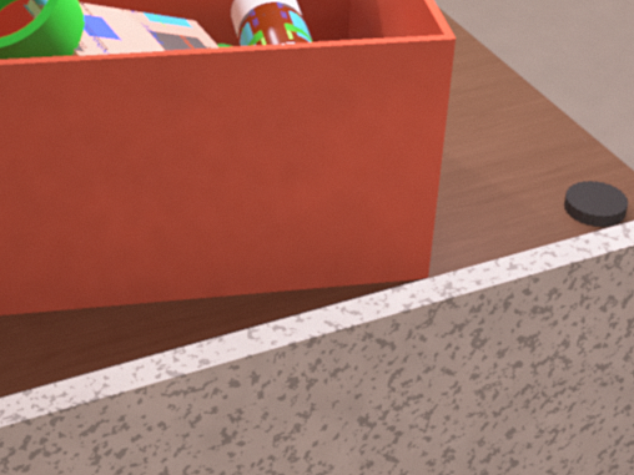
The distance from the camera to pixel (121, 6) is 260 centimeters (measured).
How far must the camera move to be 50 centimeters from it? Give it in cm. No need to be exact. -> 210 centimeters
